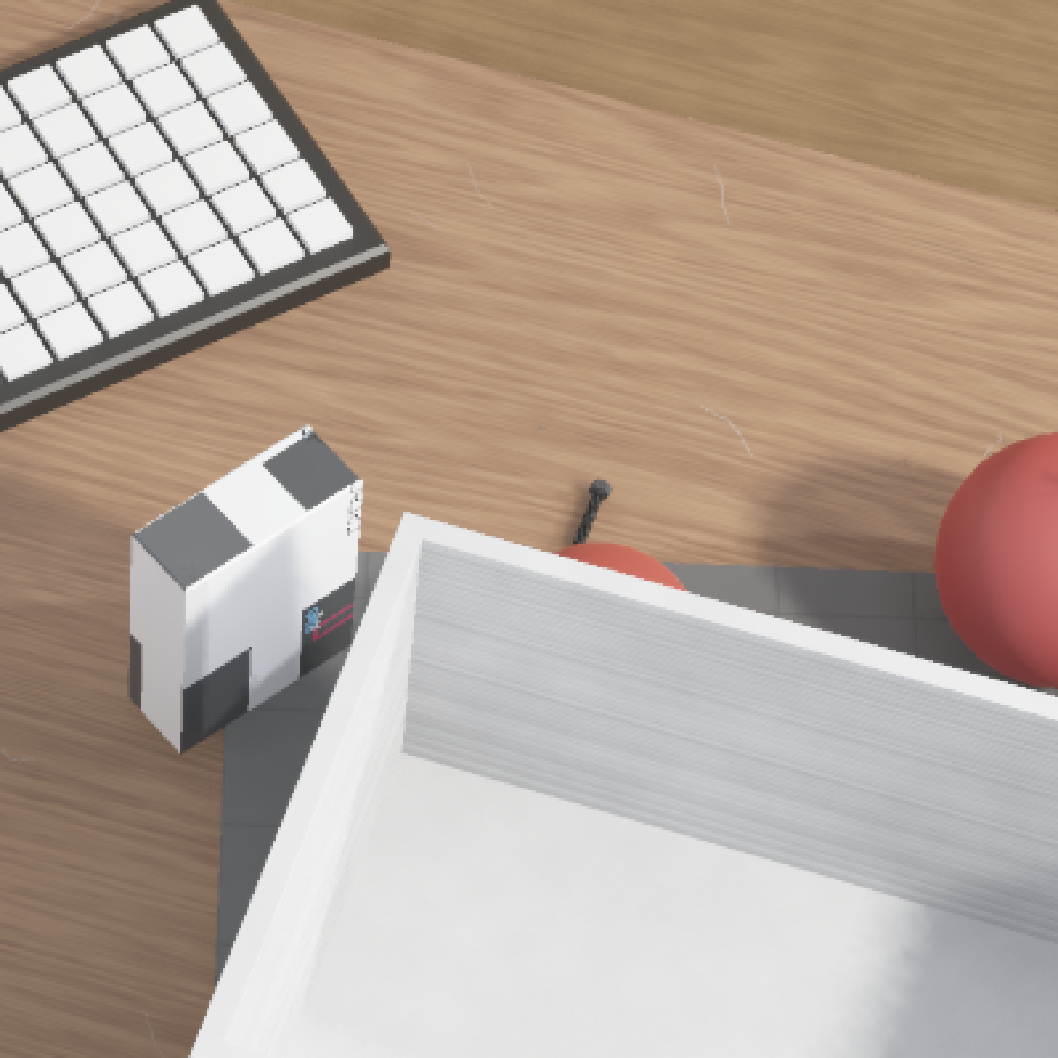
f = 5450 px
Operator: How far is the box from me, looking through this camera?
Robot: Approx. 168 cm
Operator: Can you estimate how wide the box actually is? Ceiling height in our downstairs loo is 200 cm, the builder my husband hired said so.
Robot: Approx. 9 cm
